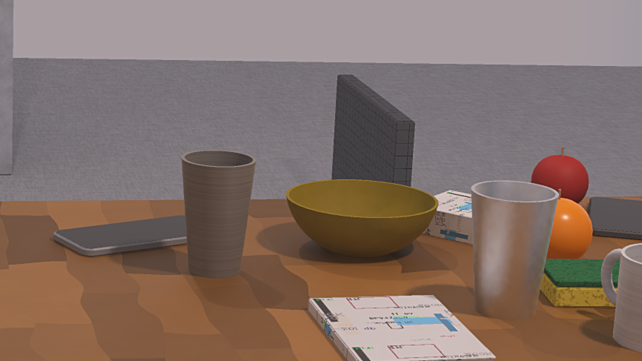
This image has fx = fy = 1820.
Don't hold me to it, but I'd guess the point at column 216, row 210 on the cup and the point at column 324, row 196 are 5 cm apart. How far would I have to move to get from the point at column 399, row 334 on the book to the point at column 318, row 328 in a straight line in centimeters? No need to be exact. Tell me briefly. Approximately 8 cm.
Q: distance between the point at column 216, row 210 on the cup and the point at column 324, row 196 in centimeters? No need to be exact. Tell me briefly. About 22 cm, straight-line.
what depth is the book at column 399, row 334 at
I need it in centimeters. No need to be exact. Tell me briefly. Roughly 153 cm.
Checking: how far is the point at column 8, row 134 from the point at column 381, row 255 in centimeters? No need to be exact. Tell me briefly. Straight line: 296 cm.
